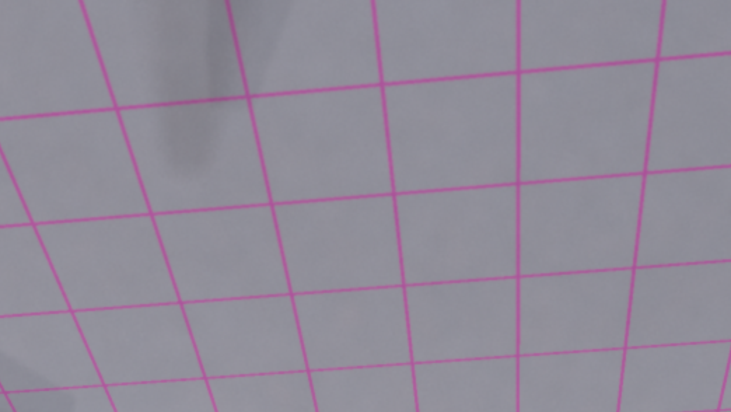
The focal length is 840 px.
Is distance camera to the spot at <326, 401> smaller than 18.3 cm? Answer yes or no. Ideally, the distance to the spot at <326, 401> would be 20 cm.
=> yes
